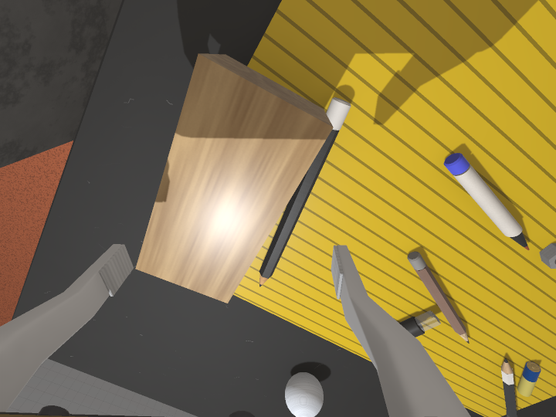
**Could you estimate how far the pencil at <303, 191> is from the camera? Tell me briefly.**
The camera depth at the pencil at <303, 191> is 164 mm.

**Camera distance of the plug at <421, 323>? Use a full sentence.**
The distance from the camera to the plug at <421, 323> is 218 mm.

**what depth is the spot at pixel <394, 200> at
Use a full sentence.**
The distance between the lens and the spot at pixel <394, 200> is 174 mm.

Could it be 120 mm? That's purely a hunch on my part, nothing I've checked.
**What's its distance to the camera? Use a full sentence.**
The camera depth at the spot at pixel <394, 200> is 174 mm.

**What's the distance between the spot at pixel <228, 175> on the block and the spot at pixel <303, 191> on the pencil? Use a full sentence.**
The vector from the spot at pixel <228, 175> on the block to the spot at pixel <303, 191> on the pencil has a length of 57 mm.

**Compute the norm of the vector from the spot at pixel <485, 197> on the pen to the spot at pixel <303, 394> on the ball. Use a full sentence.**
The straight-line distance between the spot at pixel <485, 197> on the pen and the spot at pixel <303, 394> on the ball is 235 mm.

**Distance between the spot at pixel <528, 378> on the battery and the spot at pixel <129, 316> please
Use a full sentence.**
A straight line from the spot at pixel <528, 378> on the battery to the spot at pixel <129, 316> would be 388 mm long.

